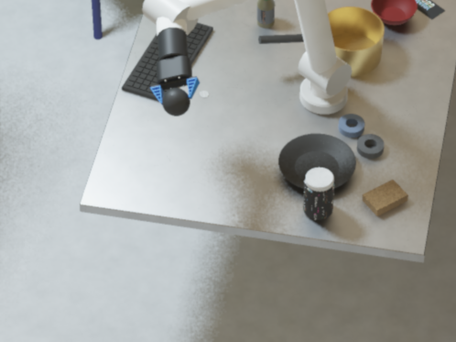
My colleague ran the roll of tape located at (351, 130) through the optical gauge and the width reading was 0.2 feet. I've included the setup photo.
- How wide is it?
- The stated value is 0.2 feet.
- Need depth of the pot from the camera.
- 17.1 feet from the camera.
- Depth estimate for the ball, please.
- 15 feet from the camera.
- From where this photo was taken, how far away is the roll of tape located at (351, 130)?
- Depth: 16.3 feet.
